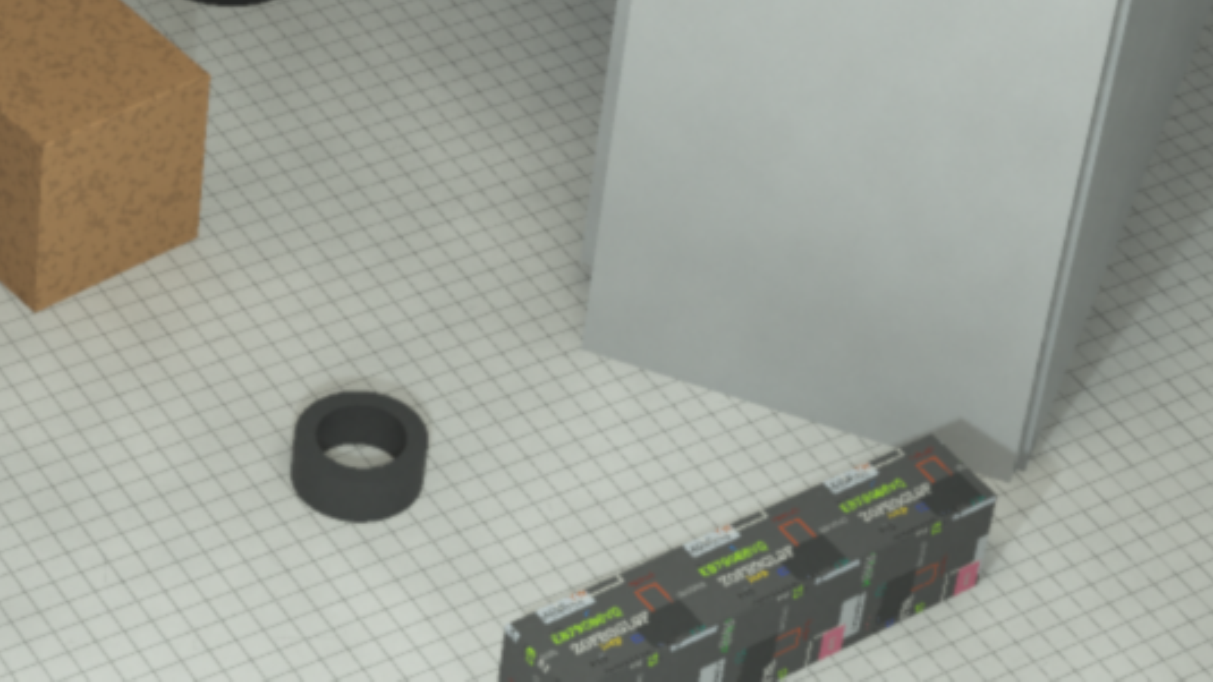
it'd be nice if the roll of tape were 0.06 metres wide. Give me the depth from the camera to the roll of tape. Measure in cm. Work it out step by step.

Real size ≈ 4.6 cm
Opposite edges: (294, 450), (425, 463)
Apparent size = √((425 − 294)² + (463 − 450)²) = 132 px
Focal length ≈ 4400 px
Distance = focal length × real size / apparent size = 4400 × 4.6 / 132 = 153.3 cm
